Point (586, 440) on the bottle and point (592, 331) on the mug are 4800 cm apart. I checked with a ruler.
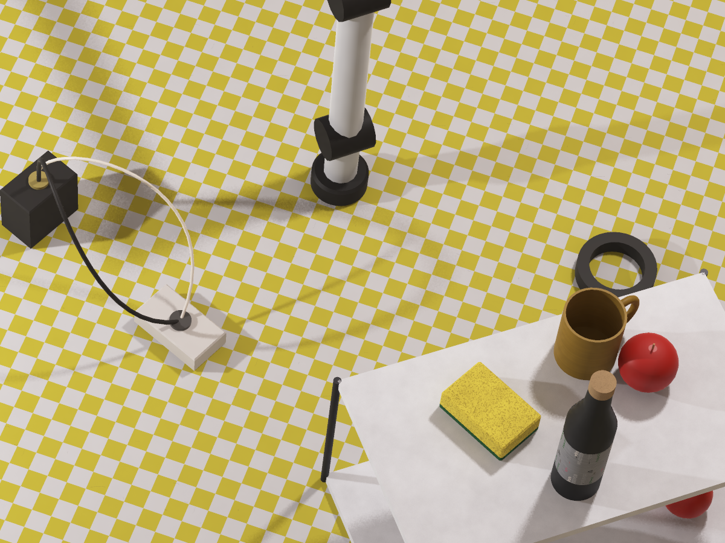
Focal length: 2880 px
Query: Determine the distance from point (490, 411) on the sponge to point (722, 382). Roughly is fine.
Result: About 30 cm.
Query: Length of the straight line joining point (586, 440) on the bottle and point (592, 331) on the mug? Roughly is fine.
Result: I think there's been a mix-up: it looks like 27 cm, not 4800 cm.
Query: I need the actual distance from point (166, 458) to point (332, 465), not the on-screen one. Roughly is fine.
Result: It's about 21 cm.
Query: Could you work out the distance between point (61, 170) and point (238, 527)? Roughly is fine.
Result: I'd say 55 cm.
